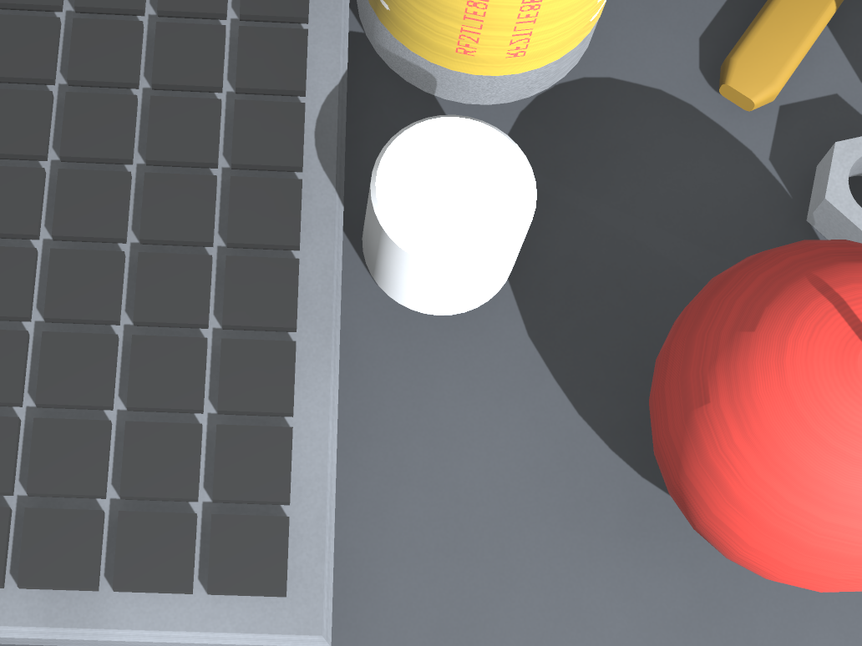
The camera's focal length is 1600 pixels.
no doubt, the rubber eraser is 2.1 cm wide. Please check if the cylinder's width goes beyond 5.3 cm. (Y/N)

N.

